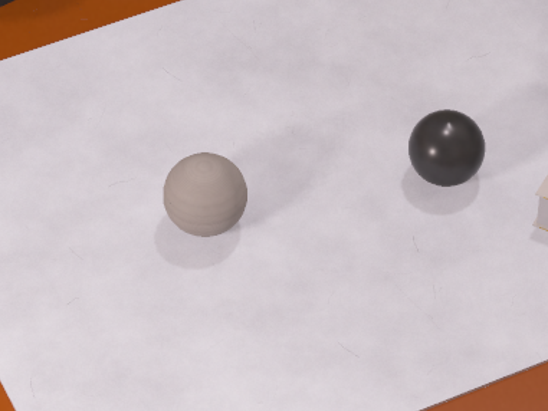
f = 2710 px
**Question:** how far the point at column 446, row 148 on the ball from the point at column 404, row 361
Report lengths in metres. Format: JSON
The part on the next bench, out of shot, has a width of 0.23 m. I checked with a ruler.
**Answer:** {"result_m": 0.12}

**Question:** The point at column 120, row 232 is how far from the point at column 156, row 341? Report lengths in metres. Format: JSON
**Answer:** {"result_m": 0.07}

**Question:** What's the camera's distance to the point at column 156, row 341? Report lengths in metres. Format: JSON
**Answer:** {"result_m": 1.34}

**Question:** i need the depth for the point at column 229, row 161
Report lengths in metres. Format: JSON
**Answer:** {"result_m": 1.37}

